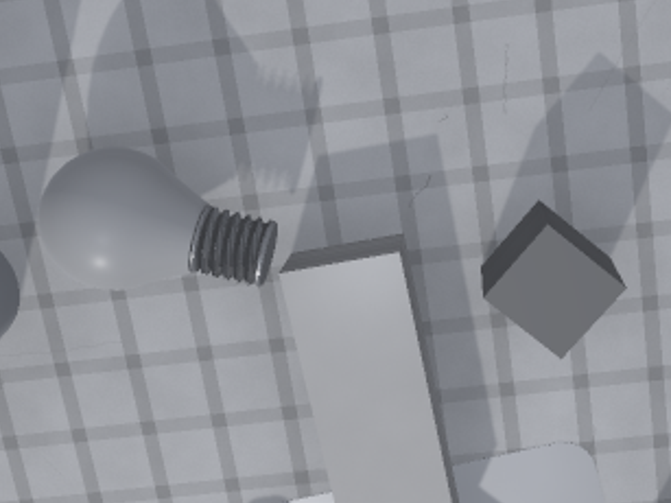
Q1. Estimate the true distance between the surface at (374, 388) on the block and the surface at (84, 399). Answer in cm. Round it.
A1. 13 centimetres

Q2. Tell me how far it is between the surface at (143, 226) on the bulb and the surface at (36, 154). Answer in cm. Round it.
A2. 7 centimetres

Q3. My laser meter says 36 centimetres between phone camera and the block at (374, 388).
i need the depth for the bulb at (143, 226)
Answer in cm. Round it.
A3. 33 centimetres

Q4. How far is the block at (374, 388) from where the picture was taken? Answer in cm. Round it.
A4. 36 centimetres

